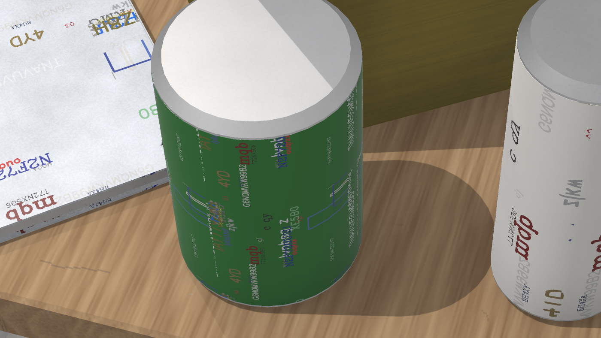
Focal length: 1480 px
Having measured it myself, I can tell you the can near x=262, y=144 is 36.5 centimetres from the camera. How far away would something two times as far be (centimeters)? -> 73
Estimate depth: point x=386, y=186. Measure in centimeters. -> 45.1
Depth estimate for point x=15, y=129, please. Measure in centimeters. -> 46.1
